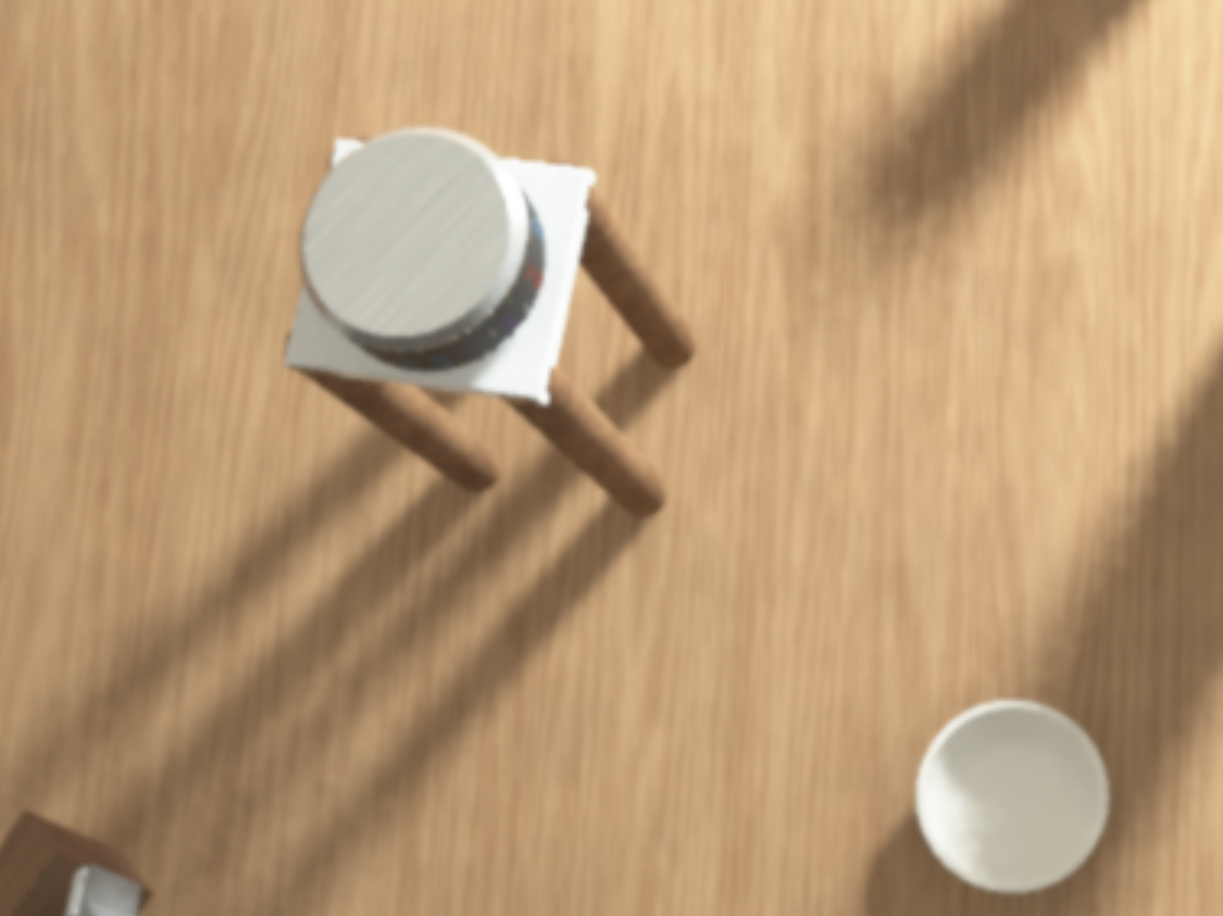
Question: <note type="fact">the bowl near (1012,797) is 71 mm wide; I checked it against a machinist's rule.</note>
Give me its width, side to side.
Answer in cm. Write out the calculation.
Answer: Real size ~ 7.1 cm (your figure)
So the width is 7.1 cm.
